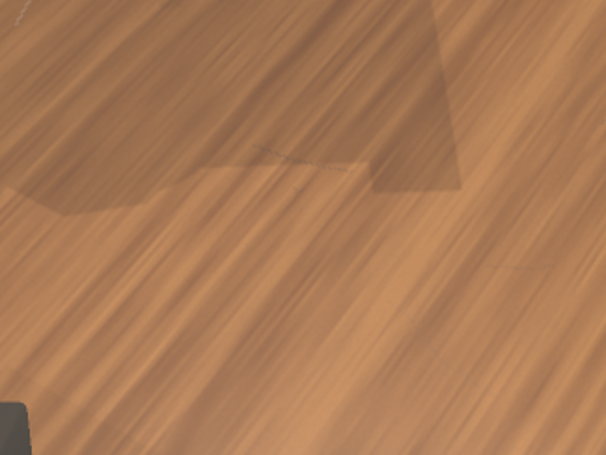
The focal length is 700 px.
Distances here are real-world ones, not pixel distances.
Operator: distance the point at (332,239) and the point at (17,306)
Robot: Roughly 7.3 centimeters.
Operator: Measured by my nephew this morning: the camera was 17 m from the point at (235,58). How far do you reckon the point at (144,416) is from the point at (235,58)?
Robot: Roughly 8.7 centimeters.
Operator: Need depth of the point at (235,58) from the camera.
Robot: It looks closer to 17.4 centimeters, so I'd double-check that 17 m.
